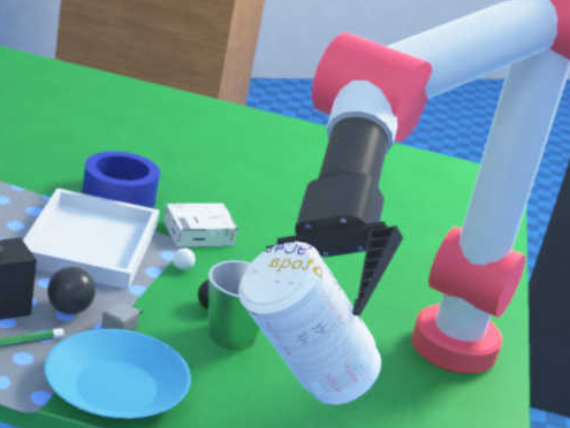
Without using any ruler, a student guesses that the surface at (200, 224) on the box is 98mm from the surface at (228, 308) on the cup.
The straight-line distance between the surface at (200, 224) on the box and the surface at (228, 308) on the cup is 249mm.
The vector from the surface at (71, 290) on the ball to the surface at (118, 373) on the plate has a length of 120mm.
